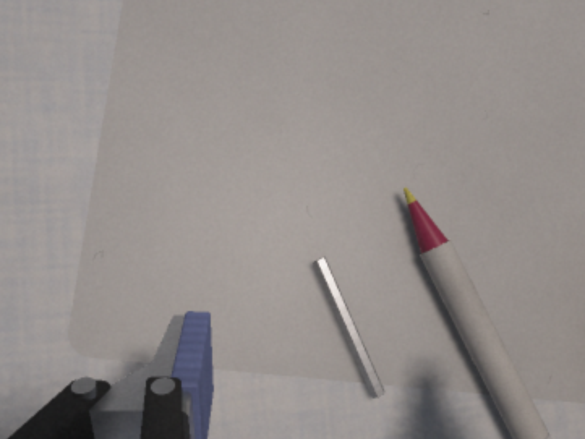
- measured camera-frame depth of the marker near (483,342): 21.2 cm
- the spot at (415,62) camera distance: 24.4 cm
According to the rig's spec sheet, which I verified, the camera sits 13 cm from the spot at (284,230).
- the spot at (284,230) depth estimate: 13 cm
